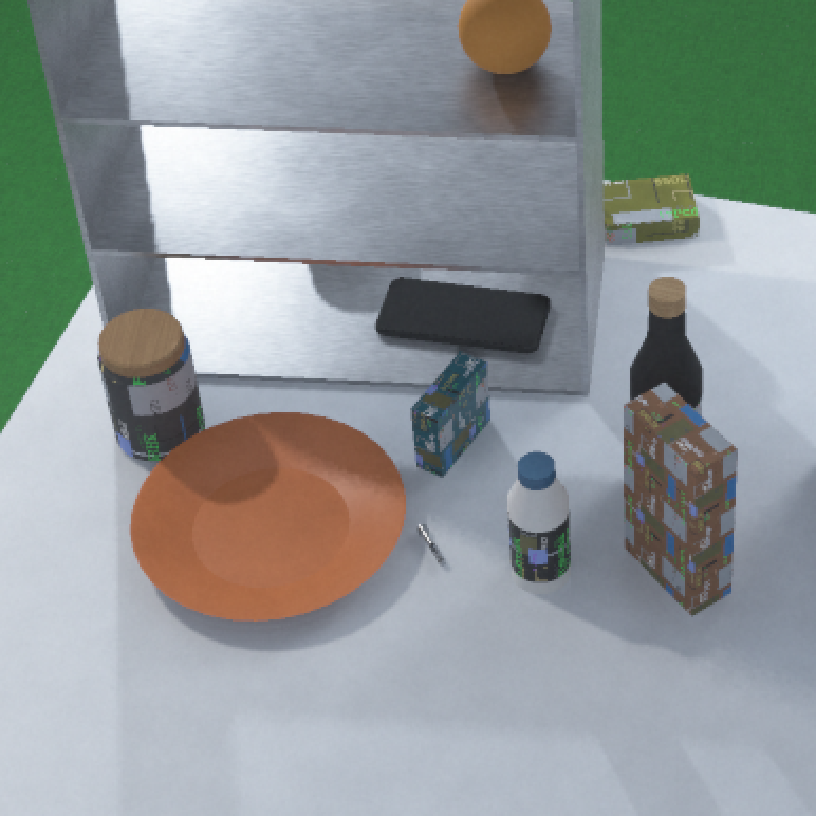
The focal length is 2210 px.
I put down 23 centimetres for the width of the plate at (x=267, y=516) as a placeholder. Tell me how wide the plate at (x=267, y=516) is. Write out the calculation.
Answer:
Depth: about 186.8 cm
Edges: (132, 516), (404, 516)
Size in the image = 404 - 132 = 272 px
Physical size = depth * size in the image / focal length = 186.8 * 272 / 2210 = 23.0 cm
